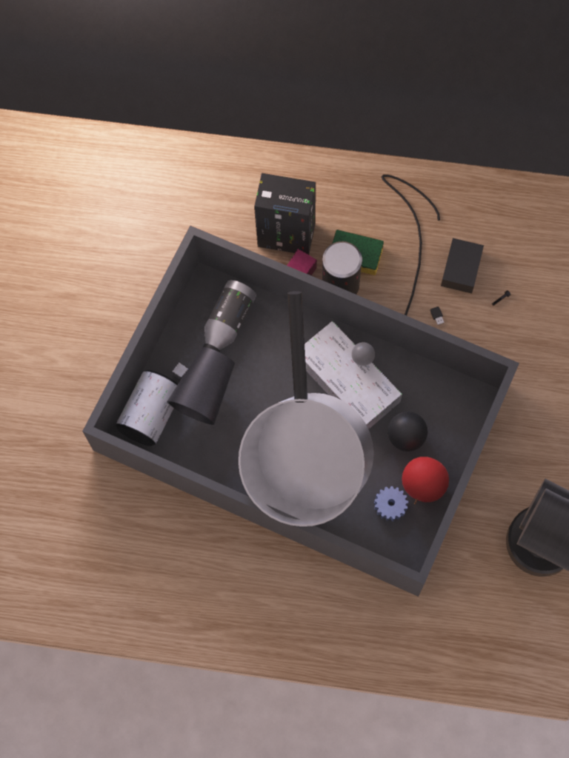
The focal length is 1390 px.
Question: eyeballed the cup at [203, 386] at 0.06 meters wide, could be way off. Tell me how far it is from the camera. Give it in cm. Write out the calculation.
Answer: Physical size: about 7.3 cm
Opposite edges: (184, 374), (224, 394)
Size in pixels = sqrt((224 - 184)^2 + (394 - 374)^2) = 45 px
Depth = focal length * physical size / size in pixels = 1390 * 7.3 / 45 = 225.5 cm
